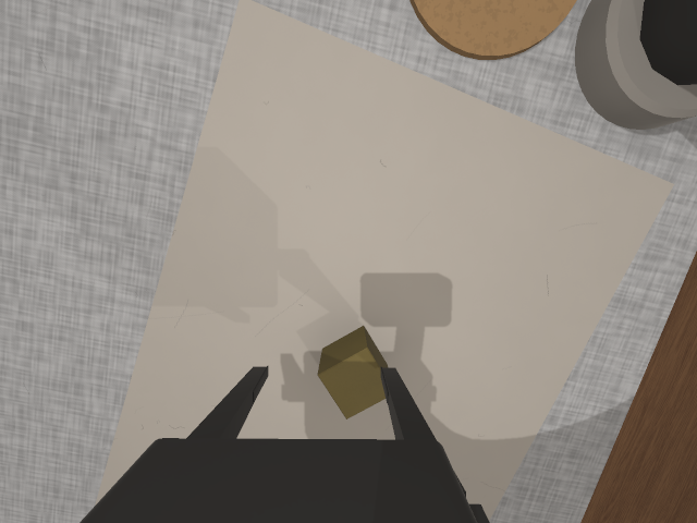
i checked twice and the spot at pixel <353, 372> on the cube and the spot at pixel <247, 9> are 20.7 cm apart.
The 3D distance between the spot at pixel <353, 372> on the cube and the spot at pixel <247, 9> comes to 20.7 cm.
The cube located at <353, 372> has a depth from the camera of 14.4 cm.
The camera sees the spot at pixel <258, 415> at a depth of 18.3 cm.
